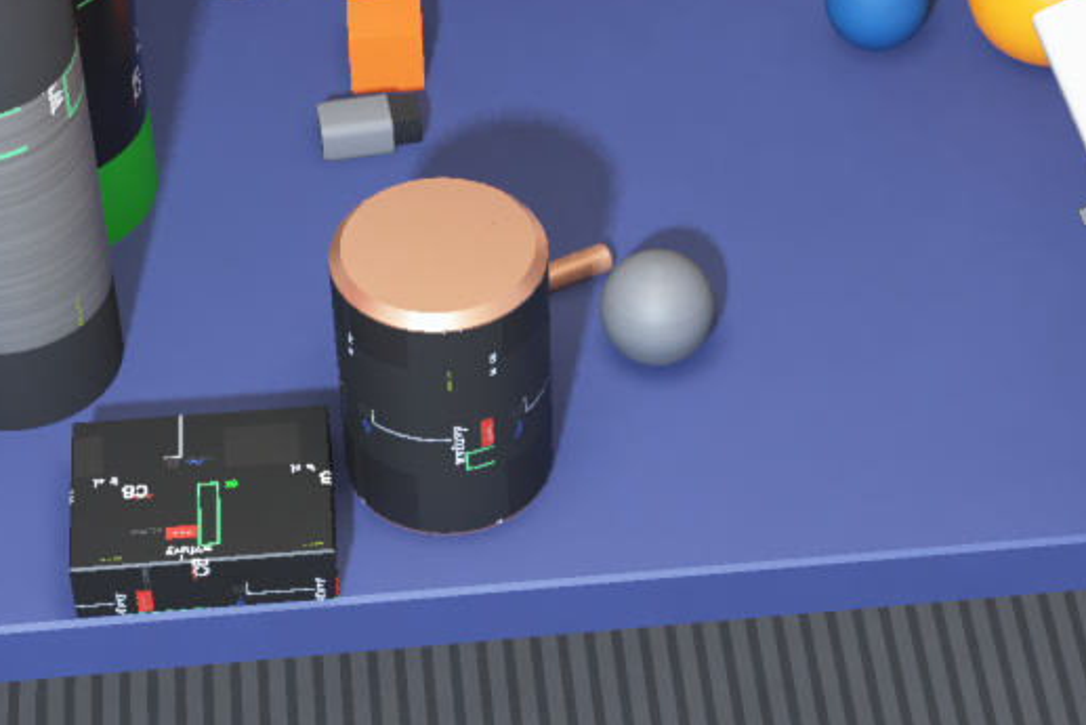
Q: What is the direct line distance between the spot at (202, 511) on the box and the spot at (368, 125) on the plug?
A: 21.4 centimetres.
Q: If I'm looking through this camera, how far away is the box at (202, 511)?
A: 116.3 centimetres.
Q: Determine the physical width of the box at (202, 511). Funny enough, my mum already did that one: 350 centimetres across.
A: It looks closer to 9 centimetres, so I'd double-check that 350 centimetres.
